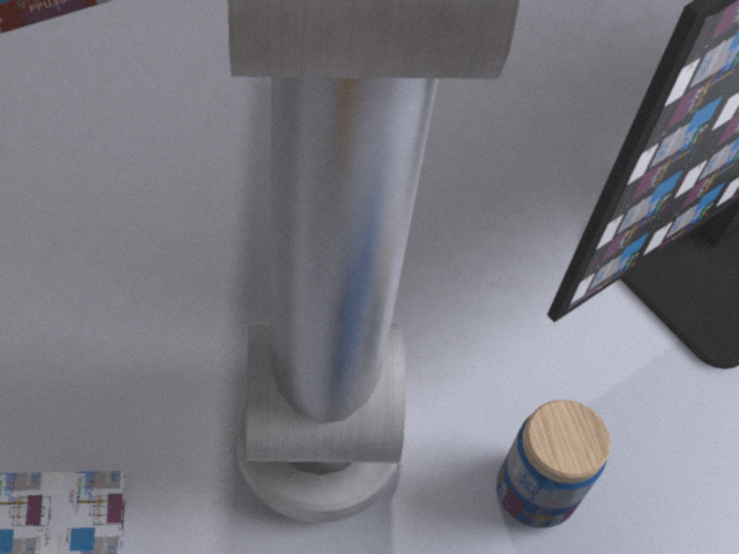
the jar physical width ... 61 millimeters.
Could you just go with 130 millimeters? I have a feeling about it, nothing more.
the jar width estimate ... 61 millimeters.
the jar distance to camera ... 784 millimeters.
